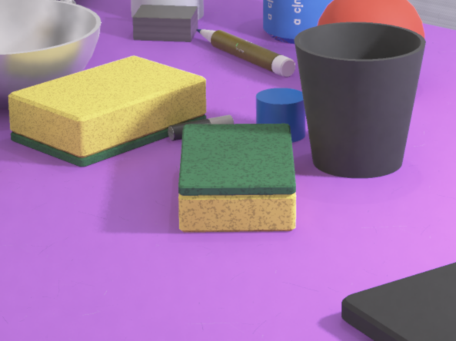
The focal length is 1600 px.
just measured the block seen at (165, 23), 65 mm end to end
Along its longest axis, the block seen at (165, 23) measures 65 mm.
